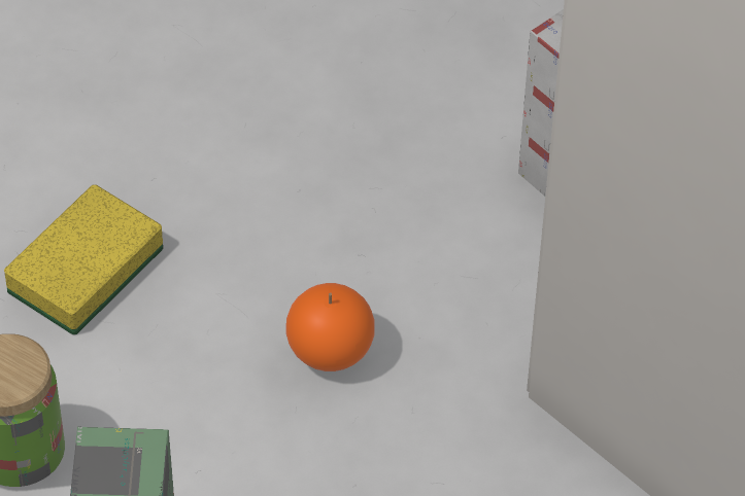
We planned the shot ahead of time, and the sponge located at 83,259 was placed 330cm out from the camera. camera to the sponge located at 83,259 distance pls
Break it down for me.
Distance = 330.0 cm (from the question)
Answer: 330.0 cm
